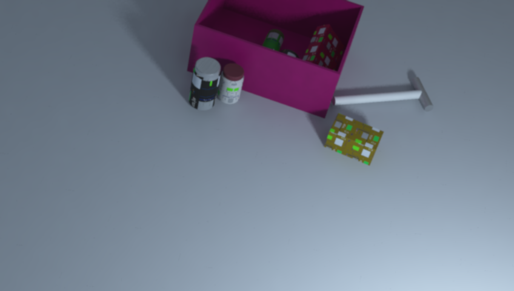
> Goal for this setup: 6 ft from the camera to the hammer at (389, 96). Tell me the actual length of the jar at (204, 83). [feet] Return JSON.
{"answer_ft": 0.5}
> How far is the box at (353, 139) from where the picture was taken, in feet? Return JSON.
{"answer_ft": 7.8}
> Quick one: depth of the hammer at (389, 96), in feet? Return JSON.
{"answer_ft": 8.4}
